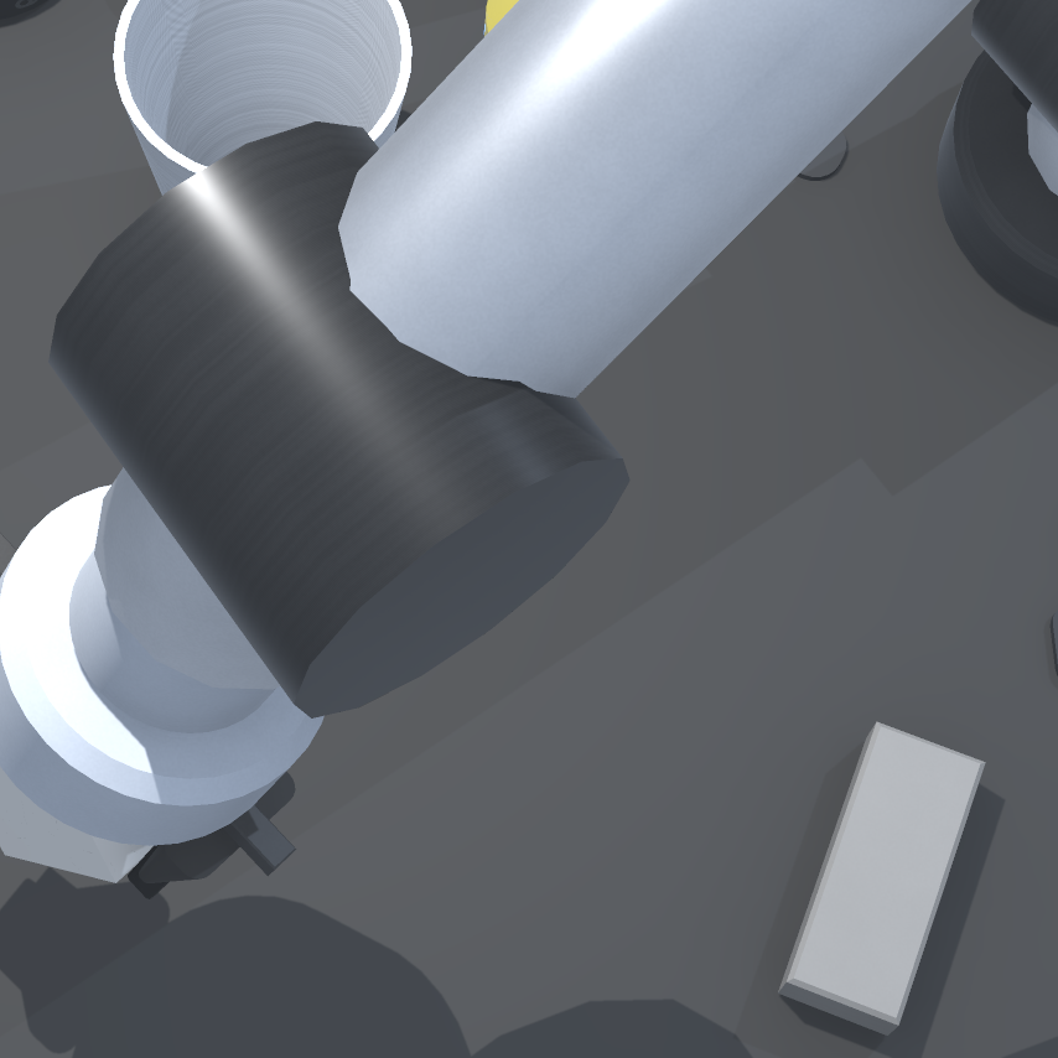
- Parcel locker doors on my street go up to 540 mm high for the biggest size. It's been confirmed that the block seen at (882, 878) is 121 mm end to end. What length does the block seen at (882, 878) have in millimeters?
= 121
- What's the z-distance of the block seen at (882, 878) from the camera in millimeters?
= 1112
